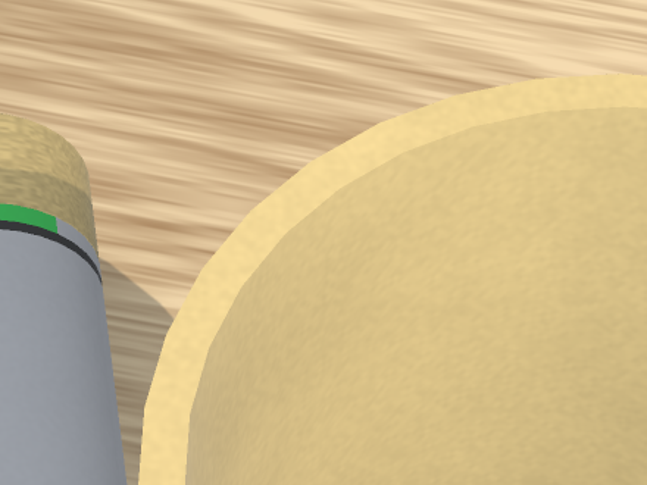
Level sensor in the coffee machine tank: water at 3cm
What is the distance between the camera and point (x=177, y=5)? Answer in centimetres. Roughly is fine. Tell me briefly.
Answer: The z-distance from the camera to point (x=177, y=5) is 39cm.
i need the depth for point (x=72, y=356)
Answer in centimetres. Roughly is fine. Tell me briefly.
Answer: The distance between the lens and point (x=72, y=356) is 33cm.
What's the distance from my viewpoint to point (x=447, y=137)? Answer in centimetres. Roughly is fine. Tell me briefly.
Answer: Seen from the camera, point (x=447, y=137) lies at a depth of 25cm.
